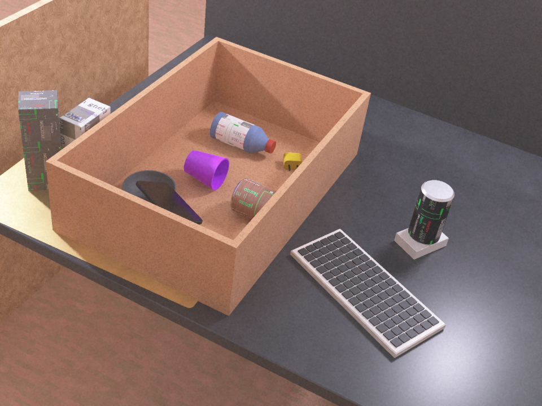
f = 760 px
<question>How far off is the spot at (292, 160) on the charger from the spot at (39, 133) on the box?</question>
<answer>0.55 meters</answer>
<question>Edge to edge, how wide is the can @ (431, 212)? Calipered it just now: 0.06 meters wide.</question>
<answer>0.06 meters</answer>
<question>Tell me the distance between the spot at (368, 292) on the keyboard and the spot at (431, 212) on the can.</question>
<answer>0.19 meters</answer>
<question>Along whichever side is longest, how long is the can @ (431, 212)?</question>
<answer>0.13 meters</answer>
